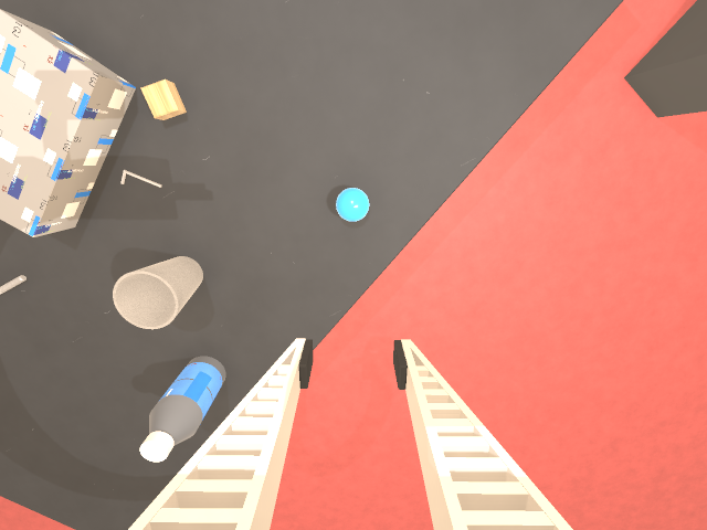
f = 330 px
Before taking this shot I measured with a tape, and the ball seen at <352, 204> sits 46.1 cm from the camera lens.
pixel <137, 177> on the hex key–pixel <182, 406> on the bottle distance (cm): 34.9
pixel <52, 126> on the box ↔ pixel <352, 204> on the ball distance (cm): 38.6
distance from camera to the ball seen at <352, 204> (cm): 46.1
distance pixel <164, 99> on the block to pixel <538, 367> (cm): 204.5
